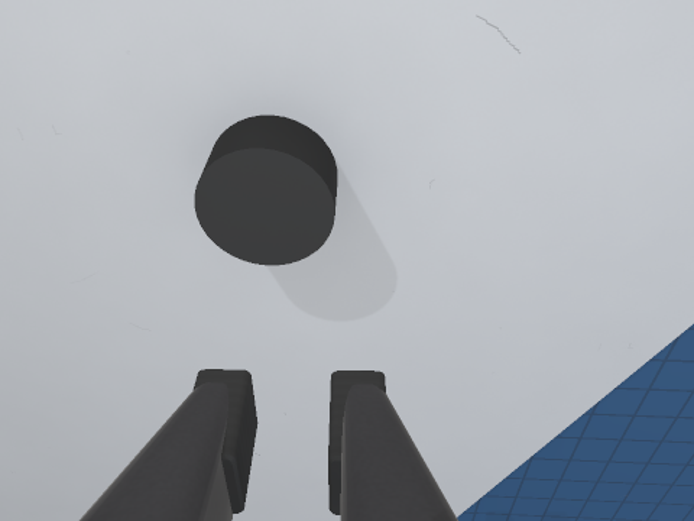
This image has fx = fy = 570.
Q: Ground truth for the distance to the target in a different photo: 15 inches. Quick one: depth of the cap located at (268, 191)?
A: 6 inches
